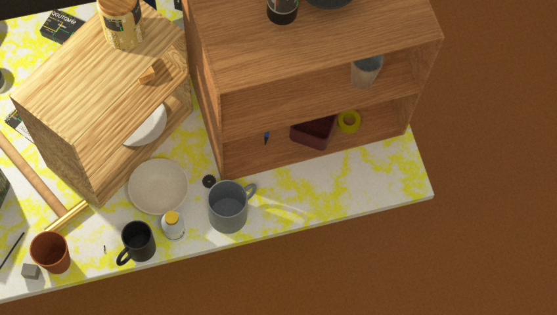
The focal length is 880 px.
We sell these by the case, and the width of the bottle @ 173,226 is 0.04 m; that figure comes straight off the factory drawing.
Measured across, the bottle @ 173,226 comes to 0.04 m.
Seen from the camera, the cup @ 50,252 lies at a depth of 1.71 m.
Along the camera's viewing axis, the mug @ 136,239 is 1.73 m out.
